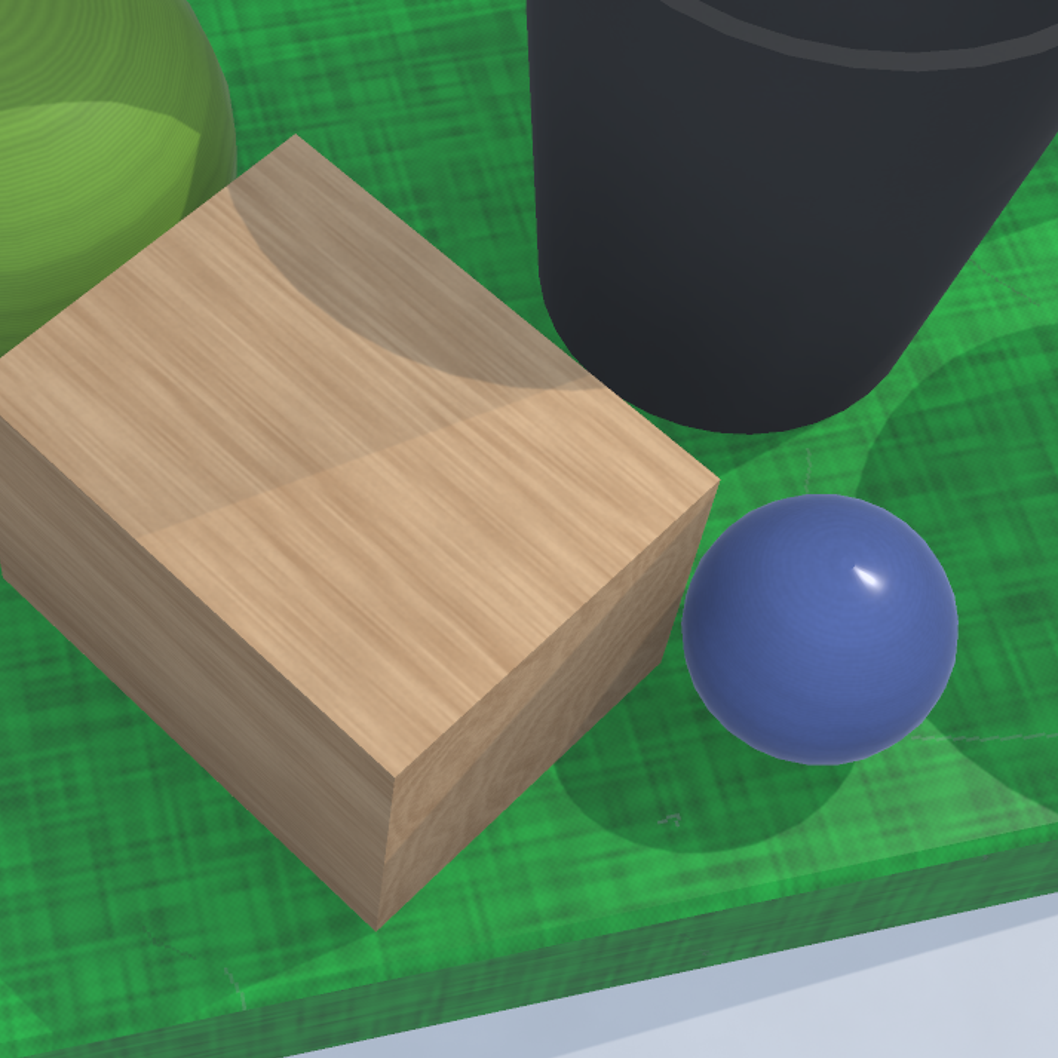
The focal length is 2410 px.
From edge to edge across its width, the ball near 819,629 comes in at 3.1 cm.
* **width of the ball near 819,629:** 3.1 cm
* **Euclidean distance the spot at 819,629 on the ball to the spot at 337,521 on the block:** 5.6 cm
